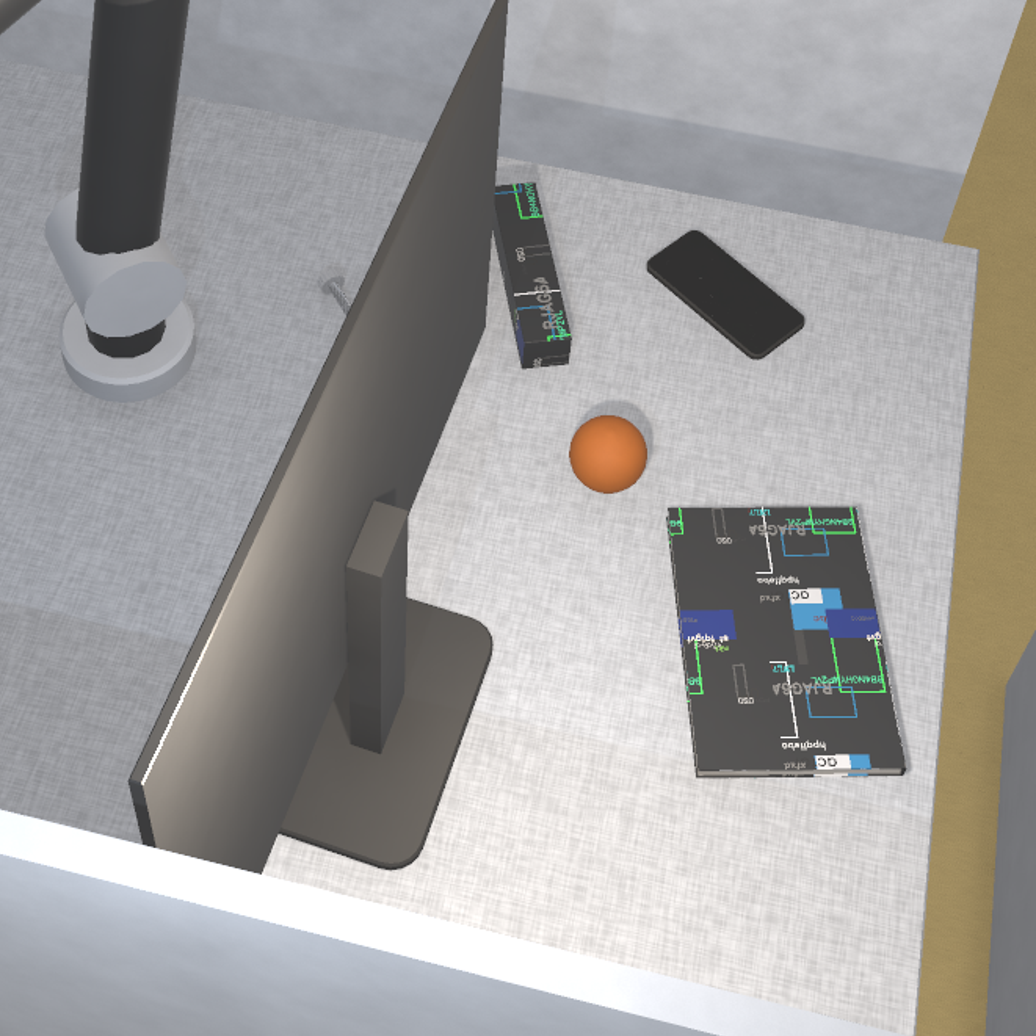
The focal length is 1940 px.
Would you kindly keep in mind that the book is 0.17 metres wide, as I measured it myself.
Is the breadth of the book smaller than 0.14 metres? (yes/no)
no

